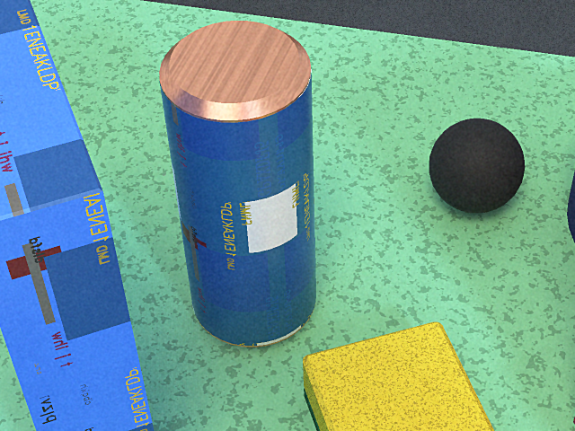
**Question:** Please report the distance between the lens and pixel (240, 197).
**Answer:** 41.2 centimetres

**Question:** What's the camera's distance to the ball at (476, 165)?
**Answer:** 50 centimetres

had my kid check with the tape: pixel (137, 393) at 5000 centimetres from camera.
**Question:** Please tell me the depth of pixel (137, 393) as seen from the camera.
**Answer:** I think there's been a mix-up: it looks like 37 centimetres, not 5000 centimetres.

